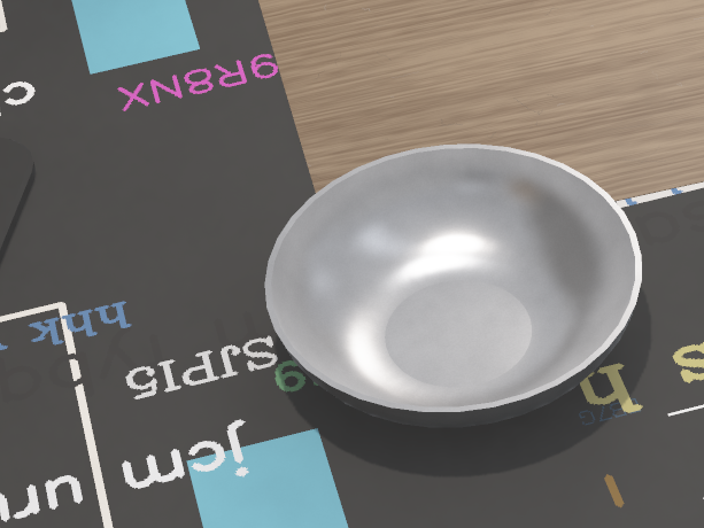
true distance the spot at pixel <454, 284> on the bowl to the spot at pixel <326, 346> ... 3 inches.
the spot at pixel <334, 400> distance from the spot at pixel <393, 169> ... 4.8 inches.
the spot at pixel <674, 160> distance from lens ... 44.4 inches.
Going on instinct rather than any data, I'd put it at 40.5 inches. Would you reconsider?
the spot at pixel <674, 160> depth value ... 44.4 inches.
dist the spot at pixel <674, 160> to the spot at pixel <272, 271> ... 8.9 inches.
